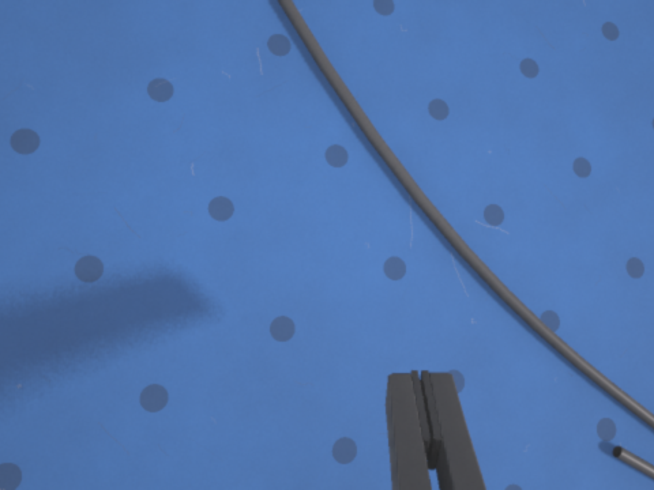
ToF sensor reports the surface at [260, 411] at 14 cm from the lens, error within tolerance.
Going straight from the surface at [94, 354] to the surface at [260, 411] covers 4.4 cm.
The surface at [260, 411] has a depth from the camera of 14 cm.
